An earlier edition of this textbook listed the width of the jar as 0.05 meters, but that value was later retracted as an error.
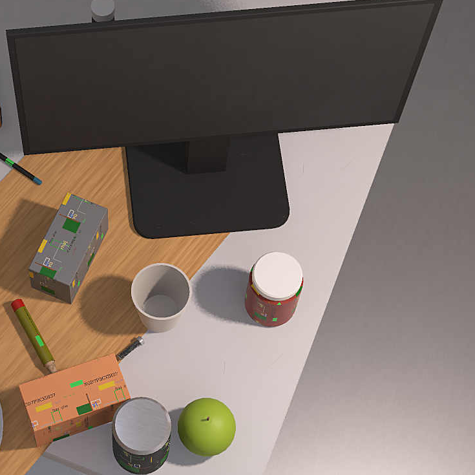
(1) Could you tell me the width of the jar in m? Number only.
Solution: 0.07
